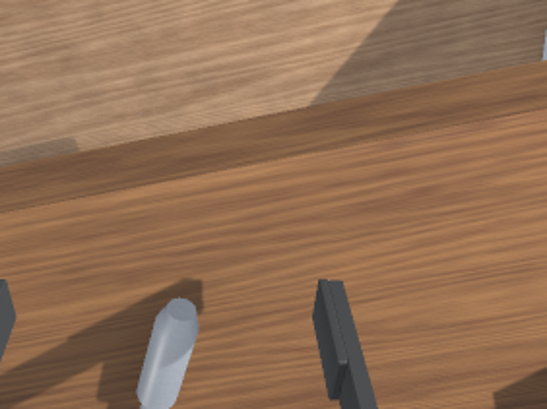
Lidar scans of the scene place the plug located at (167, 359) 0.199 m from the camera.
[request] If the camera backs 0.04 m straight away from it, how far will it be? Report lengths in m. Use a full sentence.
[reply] Going by the figure you gave, it's 0.239 m.
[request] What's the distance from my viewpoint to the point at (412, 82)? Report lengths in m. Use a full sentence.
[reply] The point at (412, 82) has a depth from the camera of 1.087 m.
